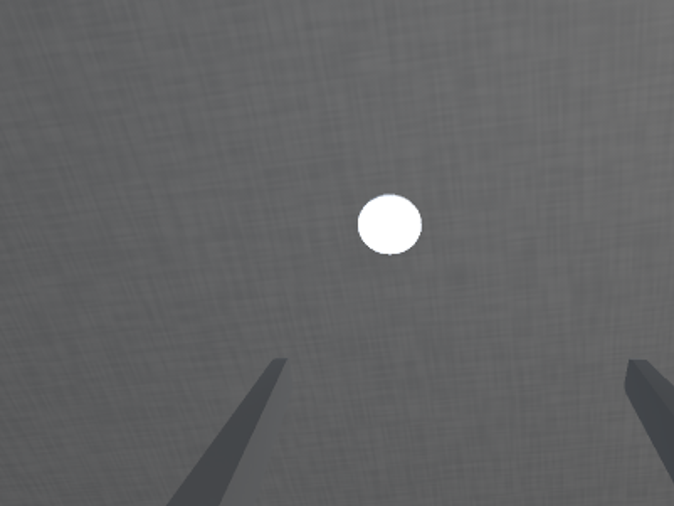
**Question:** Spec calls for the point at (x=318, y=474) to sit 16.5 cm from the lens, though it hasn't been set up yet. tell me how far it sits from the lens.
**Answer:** 20.7 cm

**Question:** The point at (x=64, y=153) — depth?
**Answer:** 15.8 cm

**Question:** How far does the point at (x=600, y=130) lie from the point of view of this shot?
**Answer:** 12.6 cm

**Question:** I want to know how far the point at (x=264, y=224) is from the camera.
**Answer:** 15.8 cm

